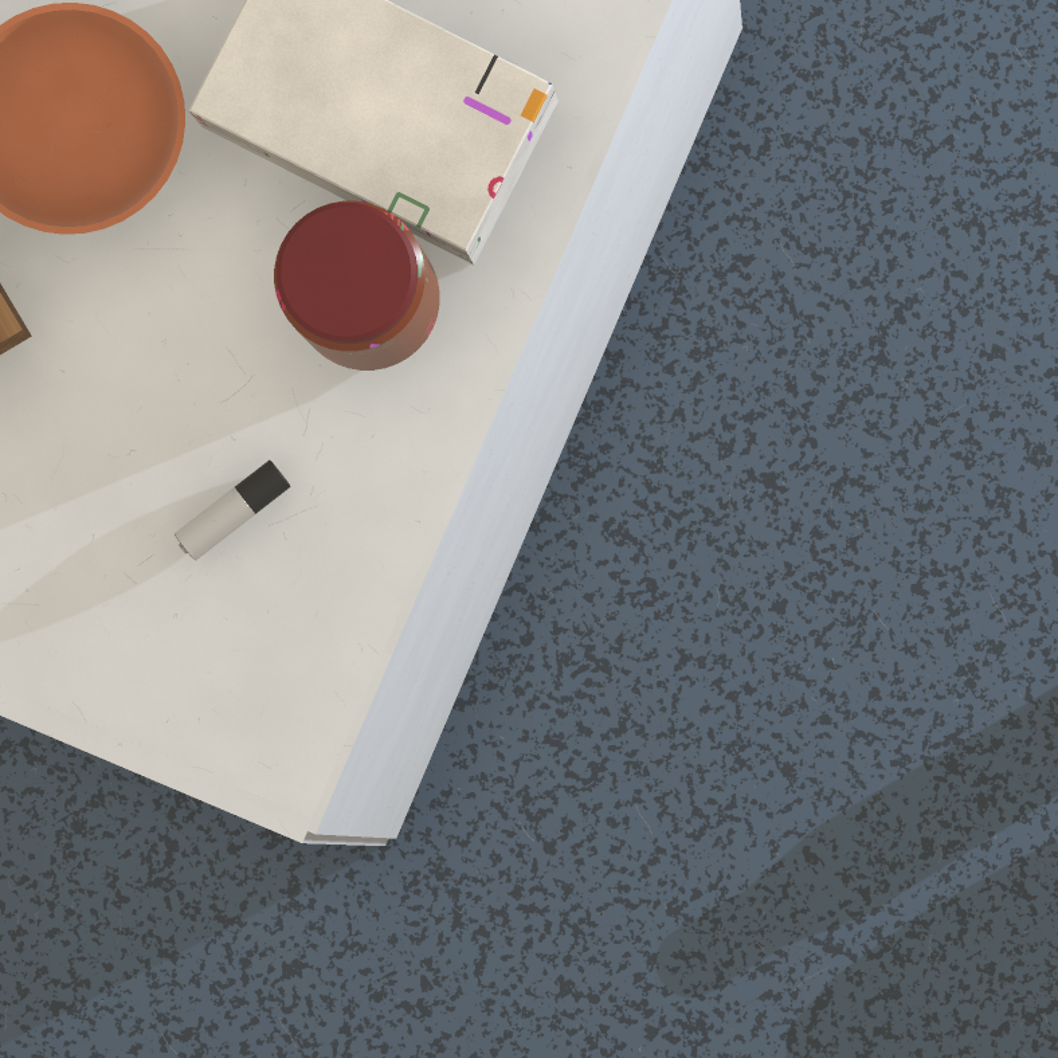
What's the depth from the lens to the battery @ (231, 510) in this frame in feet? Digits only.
9
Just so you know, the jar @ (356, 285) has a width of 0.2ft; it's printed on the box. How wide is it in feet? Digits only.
0.2
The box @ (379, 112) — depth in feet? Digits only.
9.2
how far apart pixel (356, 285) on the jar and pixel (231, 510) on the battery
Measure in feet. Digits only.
0.5
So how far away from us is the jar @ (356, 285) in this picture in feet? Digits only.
8.9
